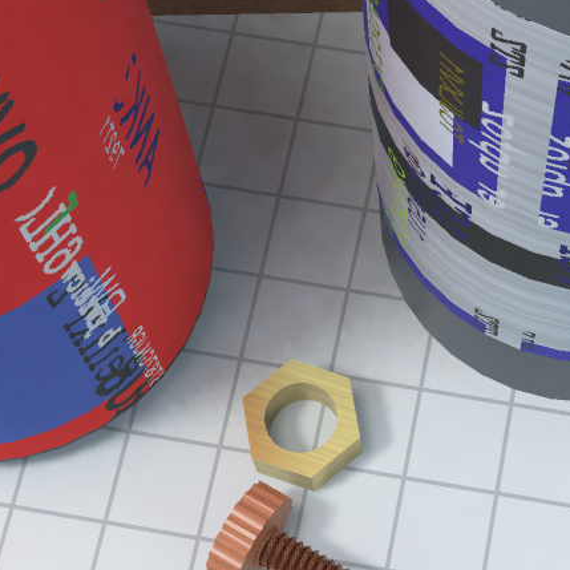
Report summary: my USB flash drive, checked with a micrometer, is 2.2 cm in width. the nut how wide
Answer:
1.3 cm
